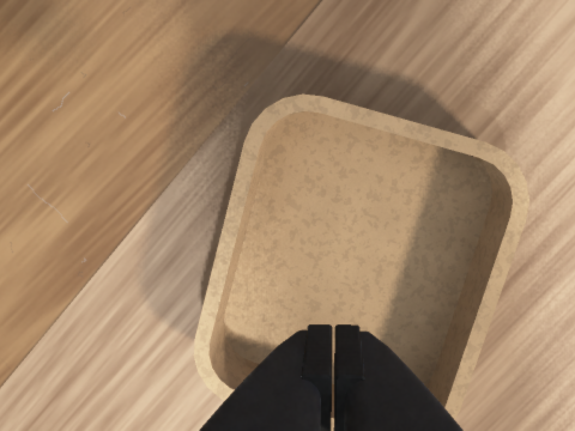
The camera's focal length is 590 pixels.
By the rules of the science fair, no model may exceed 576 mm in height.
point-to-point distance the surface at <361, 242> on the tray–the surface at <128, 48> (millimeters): 143
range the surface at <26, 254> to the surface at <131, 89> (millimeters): 99
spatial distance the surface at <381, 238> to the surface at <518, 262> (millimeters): 68
